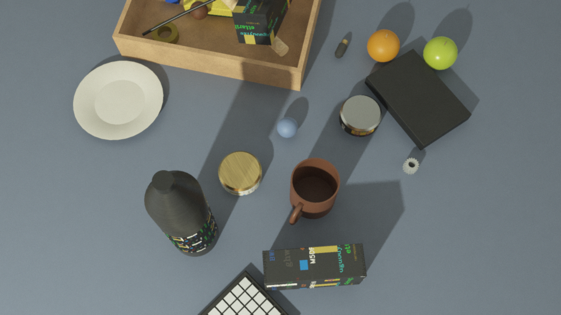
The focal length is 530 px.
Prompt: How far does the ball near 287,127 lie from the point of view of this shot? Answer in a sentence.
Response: The ball near 287,127 sits about 41.5 inches away.

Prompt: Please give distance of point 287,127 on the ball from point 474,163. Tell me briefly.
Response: Just about 15.2 inches.

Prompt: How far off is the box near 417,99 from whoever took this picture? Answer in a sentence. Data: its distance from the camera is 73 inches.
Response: It's 73 inches away.

